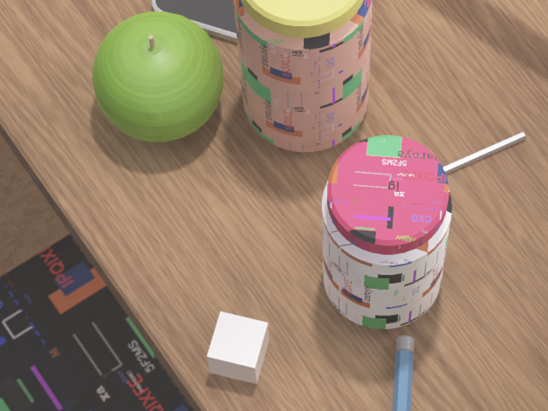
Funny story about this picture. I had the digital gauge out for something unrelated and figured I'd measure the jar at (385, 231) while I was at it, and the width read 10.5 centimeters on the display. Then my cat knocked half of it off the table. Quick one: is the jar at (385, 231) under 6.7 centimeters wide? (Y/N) N
